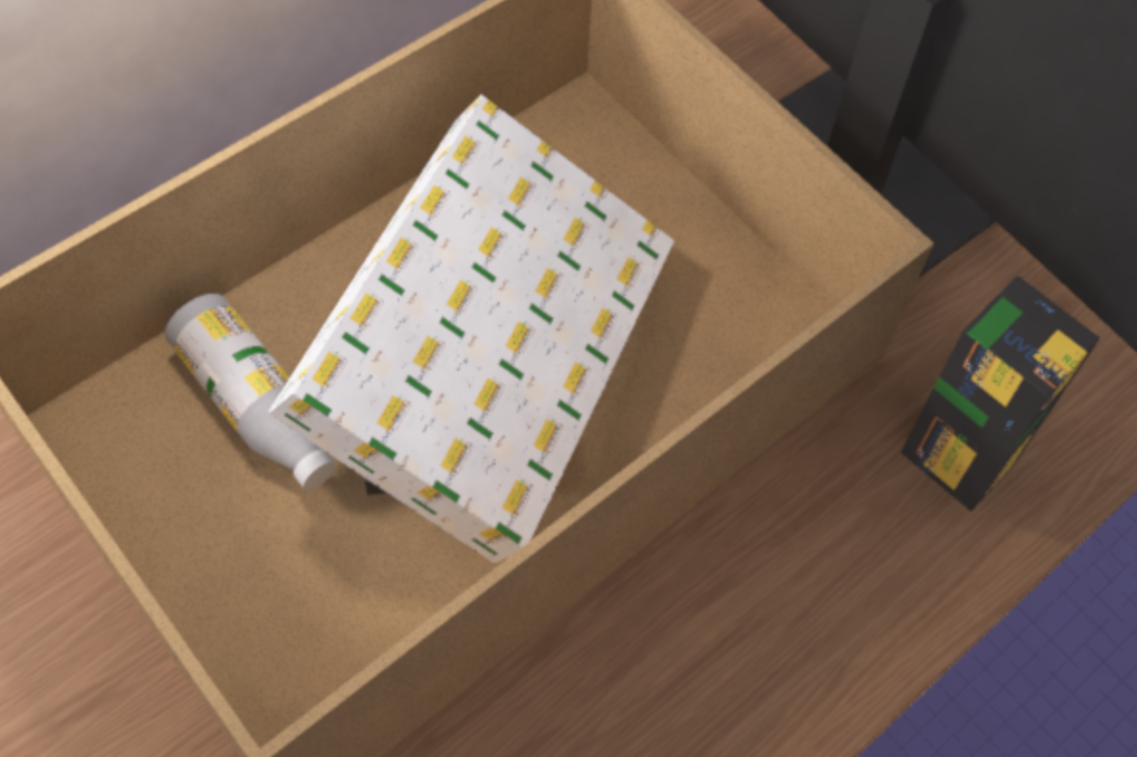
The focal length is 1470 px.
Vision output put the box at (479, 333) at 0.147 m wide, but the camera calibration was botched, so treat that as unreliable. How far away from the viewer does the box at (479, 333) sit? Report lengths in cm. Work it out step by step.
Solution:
True span ~ 20.6 cm
Edges: (371, 255), (596, 399)
Span in pixels = sqrt((596 - 371)**2 + (399 - 255)**2) = 267 px
Depth = focal length * true span / span in pixels = 1470 * 20.6 / 267 = 113.4 cm
